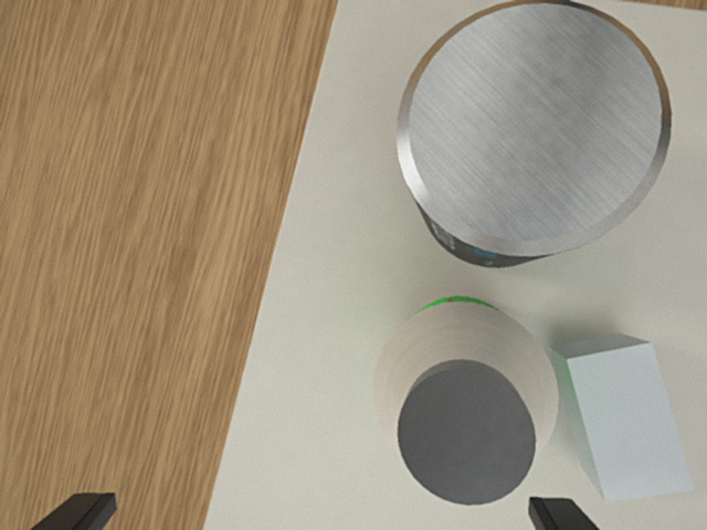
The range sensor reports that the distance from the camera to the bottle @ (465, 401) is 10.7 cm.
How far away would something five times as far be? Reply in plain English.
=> It works out to 53.5 cm.
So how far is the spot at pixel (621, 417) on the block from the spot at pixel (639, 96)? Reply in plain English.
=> The segment joining the spot at pixel (621, 417) on the block and the spot at pixel (639, 96) has a length of 12.7 cm.
